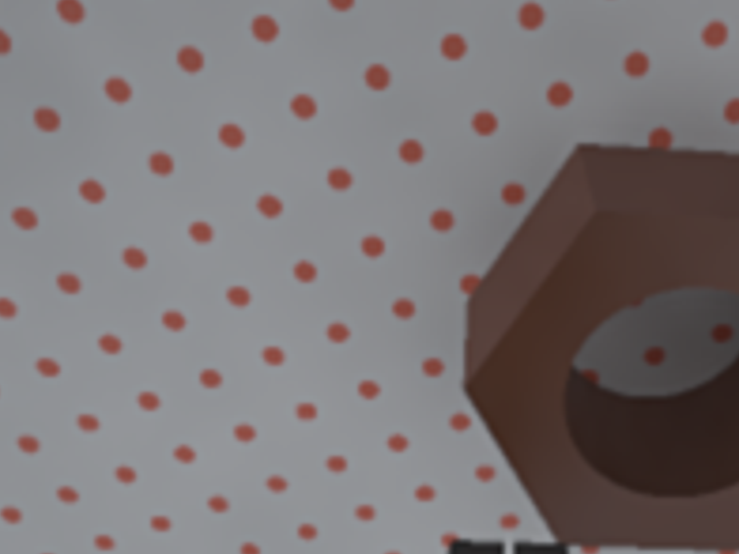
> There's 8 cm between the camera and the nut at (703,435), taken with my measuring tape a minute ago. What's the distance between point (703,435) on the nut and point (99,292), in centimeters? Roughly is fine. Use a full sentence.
The straight-line distance between point (703,435) on the nut and point (99,292) is 5 cm.
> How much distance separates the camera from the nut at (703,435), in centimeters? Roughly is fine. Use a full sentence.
The camera is separated from the nut at (703,435) by 8 cm.
